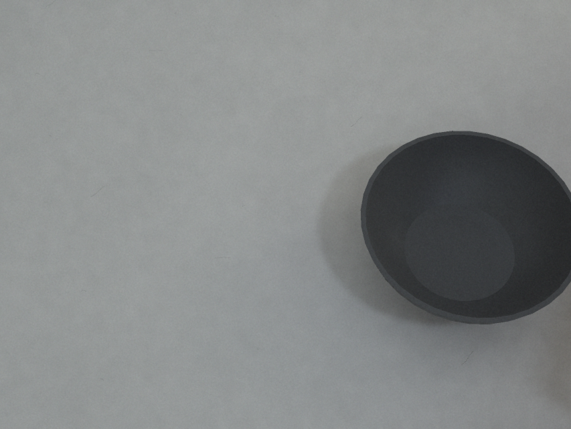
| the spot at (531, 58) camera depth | 565 mm |
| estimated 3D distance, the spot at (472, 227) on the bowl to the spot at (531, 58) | 159 mm |
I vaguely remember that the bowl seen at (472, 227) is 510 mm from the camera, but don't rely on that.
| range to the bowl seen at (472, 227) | 487 mm |
